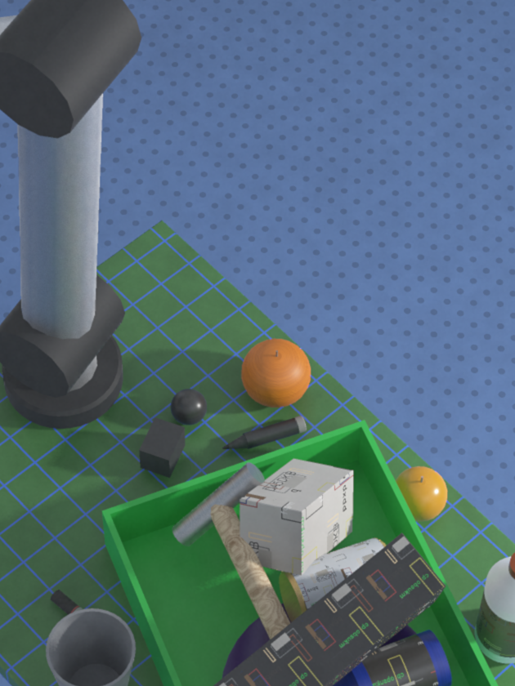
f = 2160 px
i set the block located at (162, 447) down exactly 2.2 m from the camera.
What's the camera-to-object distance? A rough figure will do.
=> 2.2 m.
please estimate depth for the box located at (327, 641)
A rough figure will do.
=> Around 1.9 m.
